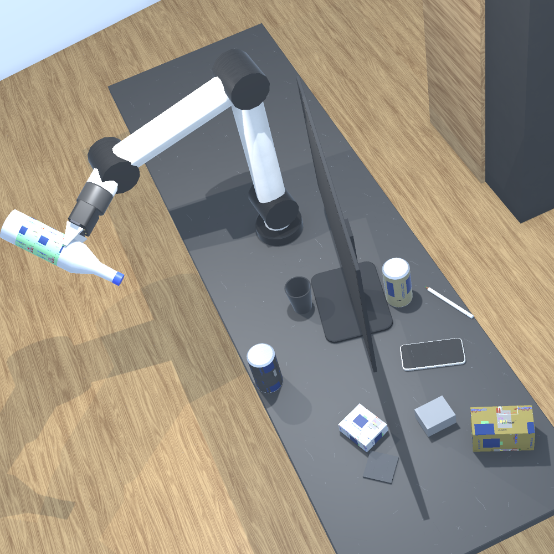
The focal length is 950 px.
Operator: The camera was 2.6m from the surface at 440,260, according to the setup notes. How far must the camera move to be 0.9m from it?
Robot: 1.7m
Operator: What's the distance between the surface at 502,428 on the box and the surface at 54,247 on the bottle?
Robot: 0.87m
